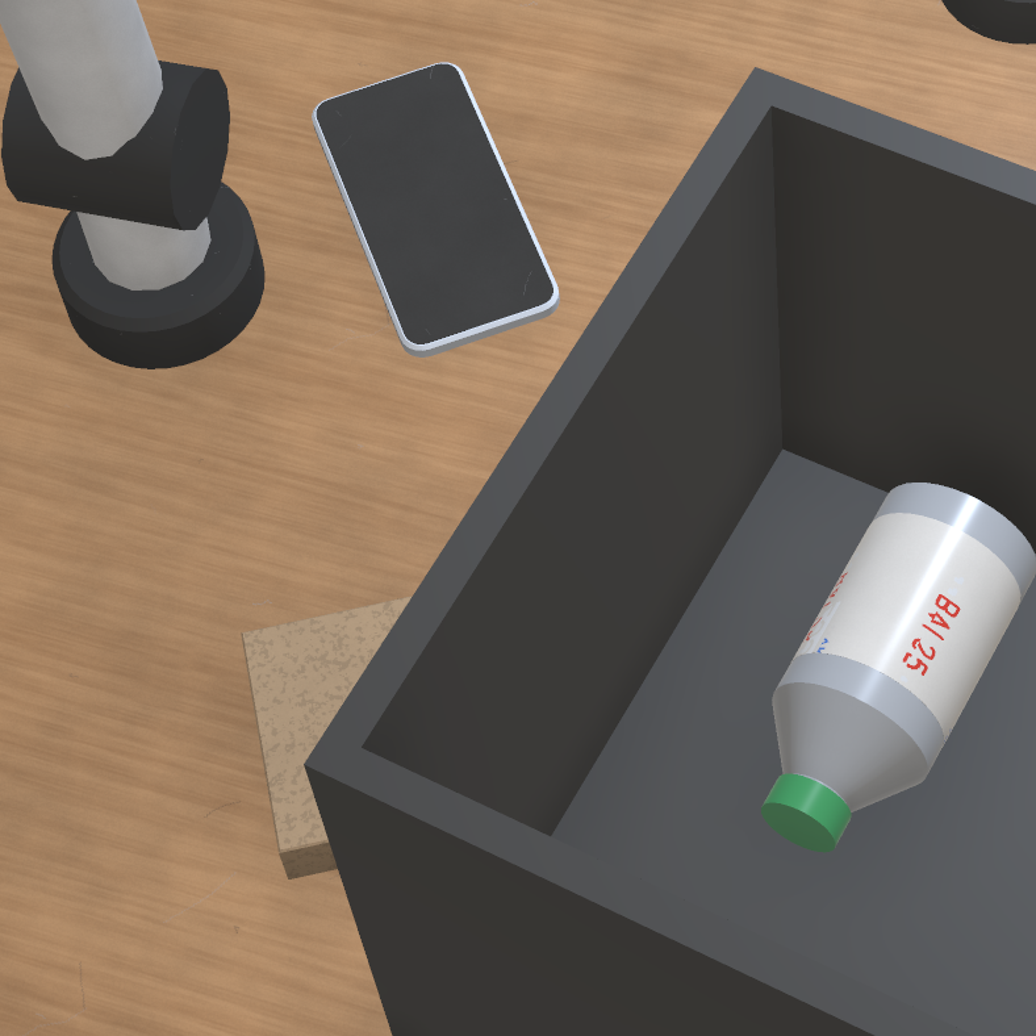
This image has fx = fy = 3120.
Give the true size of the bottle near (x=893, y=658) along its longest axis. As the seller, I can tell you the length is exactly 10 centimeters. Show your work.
Physical span = 10.0 cm (from the question)
There's nothing to calculate: the length is 10.0 cm.
